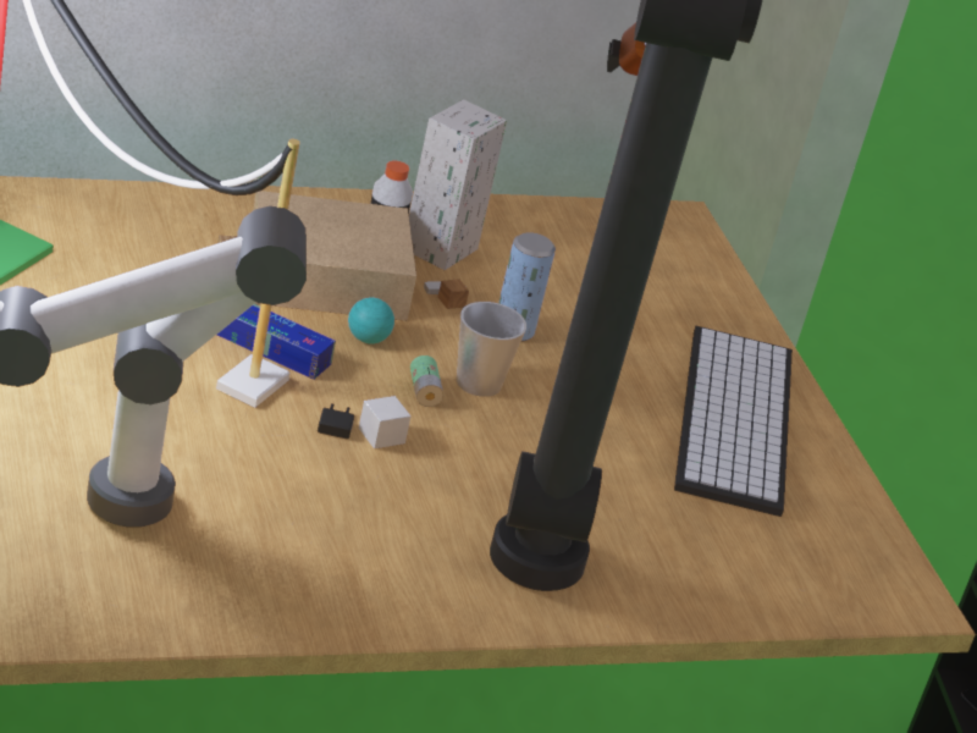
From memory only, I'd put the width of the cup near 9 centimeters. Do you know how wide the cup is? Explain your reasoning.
Depth ≈ 272.2 cm
Edges: (458, 347), (515, 351)
Size in pixels = sqrt((515 - 458)^2 + (351 - 347)^2) = 57 px
Focal length ≈ 2280 px
Actual size = depth * size in pixels / focal length = 272.2 * 57 / 2280 = 6.8 cm
